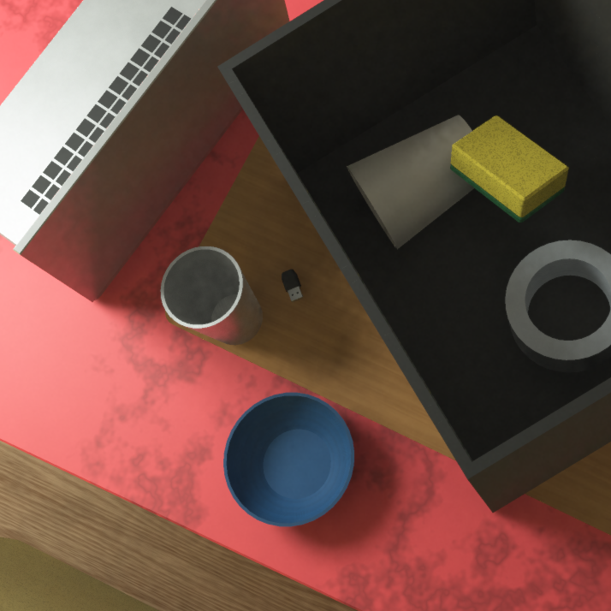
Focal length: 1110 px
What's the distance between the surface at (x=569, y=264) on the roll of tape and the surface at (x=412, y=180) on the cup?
162 mm.
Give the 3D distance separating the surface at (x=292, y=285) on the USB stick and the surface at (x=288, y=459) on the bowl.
170 mm.
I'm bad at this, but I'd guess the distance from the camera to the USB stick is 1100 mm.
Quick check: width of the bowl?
121 mm.
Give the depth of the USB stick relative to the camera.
1087 mm.
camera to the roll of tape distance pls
1013 mm.
